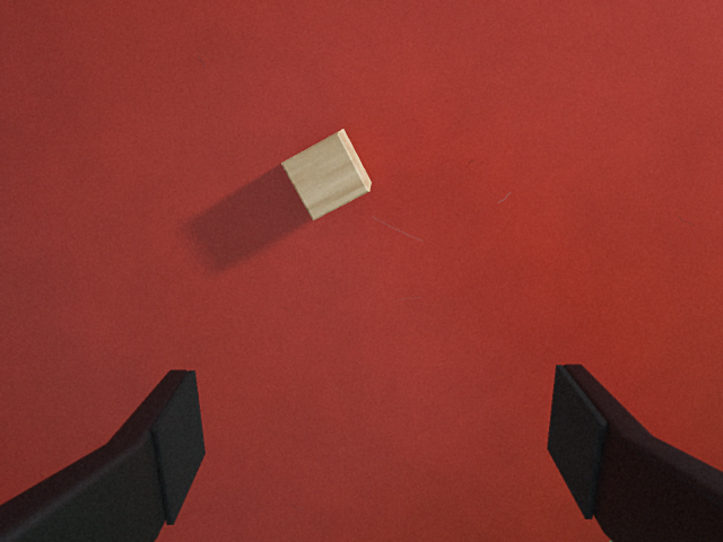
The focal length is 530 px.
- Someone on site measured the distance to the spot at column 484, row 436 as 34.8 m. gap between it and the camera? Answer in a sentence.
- I think there's been a mix-up: it looks like 34.8 cm, not 34.8 m.
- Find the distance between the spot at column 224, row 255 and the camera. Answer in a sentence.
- It's 31.8 cm away.
